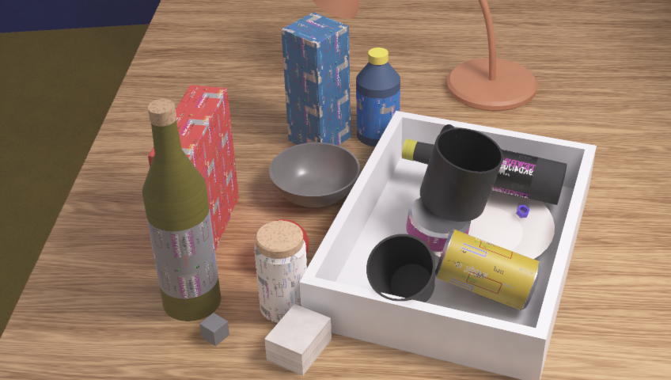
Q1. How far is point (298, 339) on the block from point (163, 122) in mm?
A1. Roughly 304 millimetres in a straight line.

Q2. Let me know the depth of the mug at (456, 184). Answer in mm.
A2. About 1262 millimetres from the camera.

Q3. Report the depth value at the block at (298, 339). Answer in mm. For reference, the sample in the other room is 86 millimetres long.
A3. The depth is 1167 millimetres.

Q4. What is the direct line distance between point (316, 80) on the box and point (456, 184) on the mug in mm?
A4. Approximately 298 millimetres.

